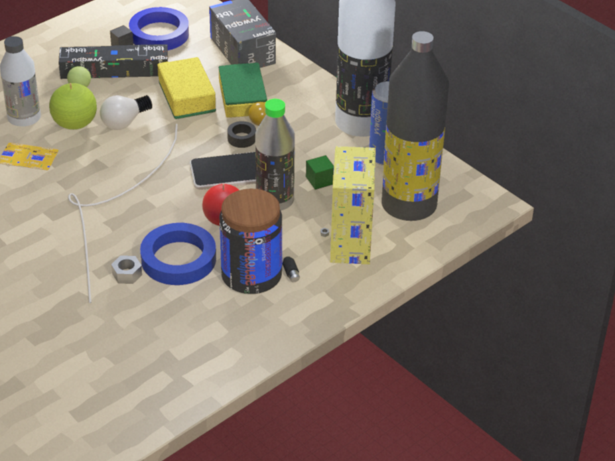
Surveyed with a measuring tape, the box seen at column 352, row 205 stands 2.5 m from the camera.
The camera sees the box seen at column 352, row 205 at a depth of 2.5 m.
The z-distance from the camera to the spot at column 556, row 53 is 2.93 m.
